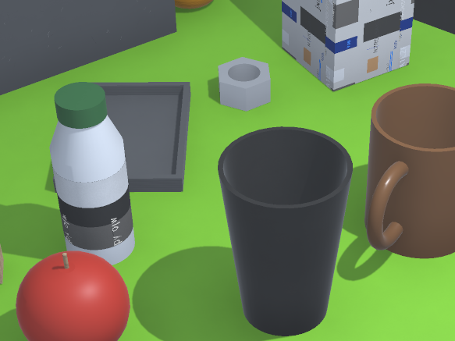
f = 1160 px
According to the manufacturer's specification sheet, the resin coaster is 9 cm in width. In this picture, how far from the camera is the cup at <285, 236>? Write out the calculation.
Actual span ≈ 6.5 cm
Edges: (230, 240), (342, 220)
Span in the image = sqrt((342 - 230)^2 + (240 - 220)^2) = 114 px
Distance = focal length * actual span / span in the image = 1160 * 6.5 / 114 = 66.1 cm
